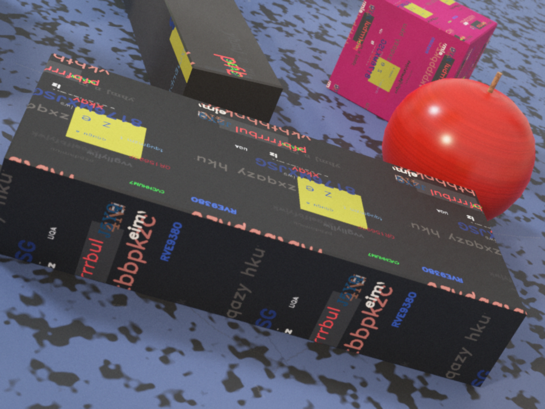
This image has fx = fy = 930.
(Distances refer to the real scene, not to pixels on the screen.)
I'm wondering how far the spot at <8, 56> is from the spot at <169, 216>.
175 millimeters
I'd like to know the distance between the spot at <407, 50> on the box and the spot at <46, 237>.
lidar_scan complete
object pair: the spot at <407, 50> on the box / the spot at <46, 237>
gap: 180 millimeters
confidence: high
180 millimeters
